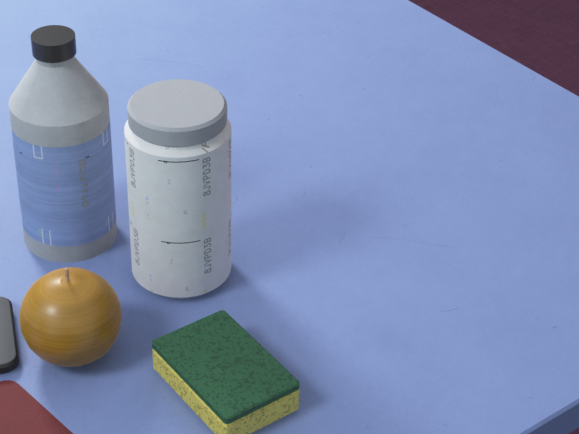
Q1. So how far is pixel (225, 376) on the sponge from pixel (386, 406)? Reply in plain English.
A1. Around 10.7 centimetres.

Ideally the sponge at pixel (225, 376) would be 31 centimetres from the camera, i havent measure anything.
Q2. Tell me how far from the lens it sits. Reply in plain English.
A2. About 82.8 centimetres from the camera.

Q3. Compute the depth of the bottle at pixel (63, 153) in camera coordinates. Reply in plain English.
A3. About 90.2 centimetres.

